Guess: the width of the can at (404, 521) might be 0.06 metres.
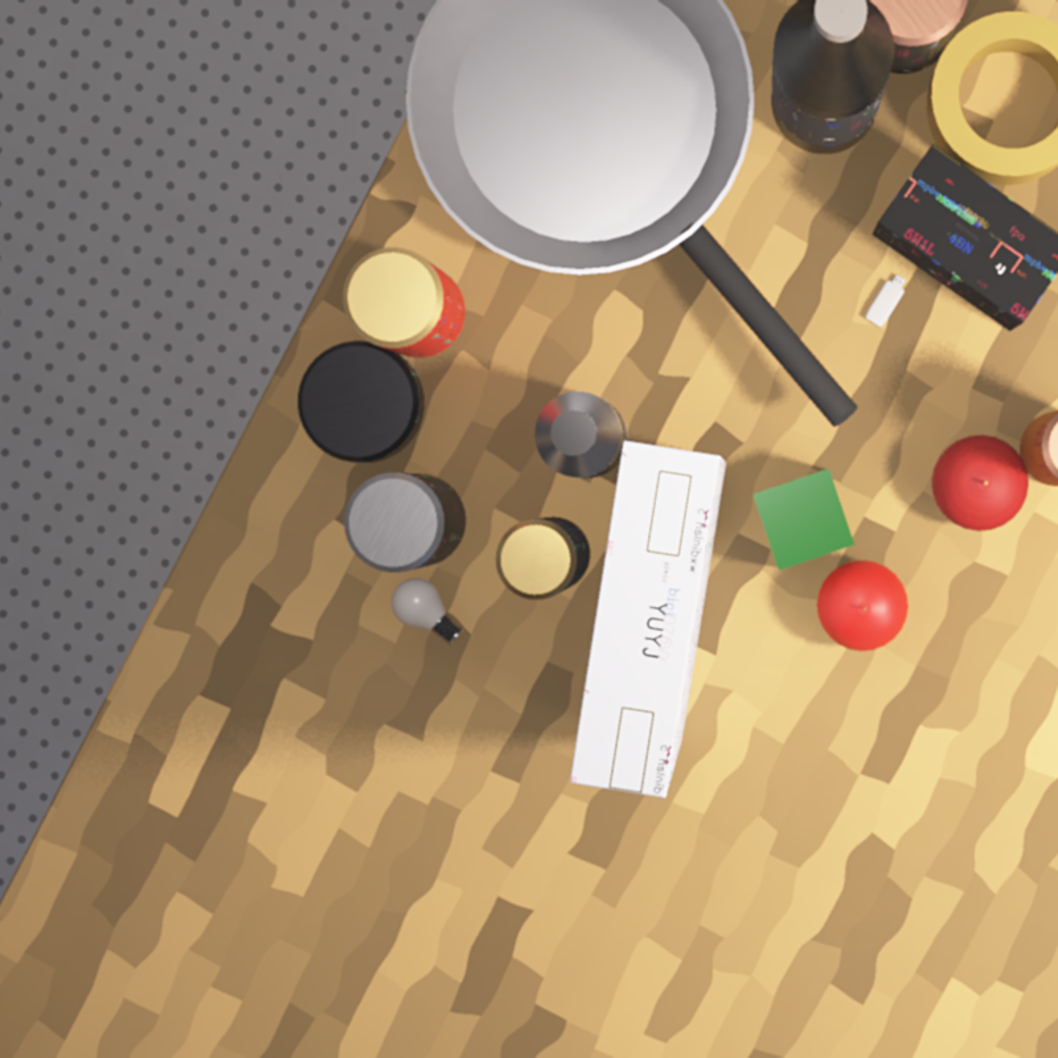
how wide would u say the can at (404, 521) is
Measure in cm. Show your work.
Depth ≈ 147.7 cm
Endpoints: (405, 474), (405, 570)
Apparent span = 570 - 474 = 96 px
Focal length ≈ 2250 px
Real span = depth × apparent span / focal length = 147.7 × 96 / 2250 = 6.3 cm
